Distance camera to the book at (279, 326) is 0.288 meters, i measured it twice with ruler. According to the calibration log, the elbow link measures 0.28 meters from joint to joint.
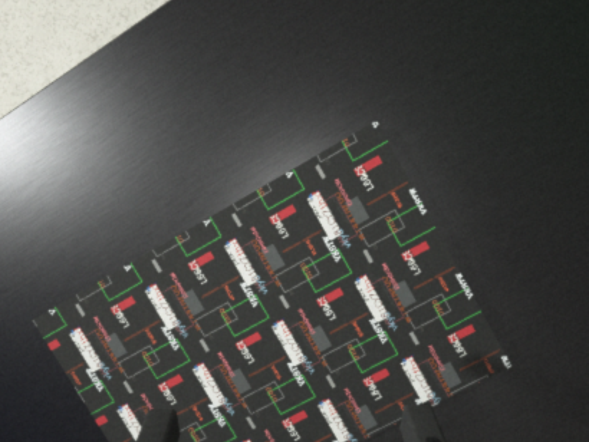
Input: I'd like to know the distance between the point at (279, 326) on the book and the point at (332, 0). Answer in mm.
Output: 247 mm
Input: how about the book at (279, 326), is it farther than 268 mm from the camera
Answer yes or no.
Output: yes
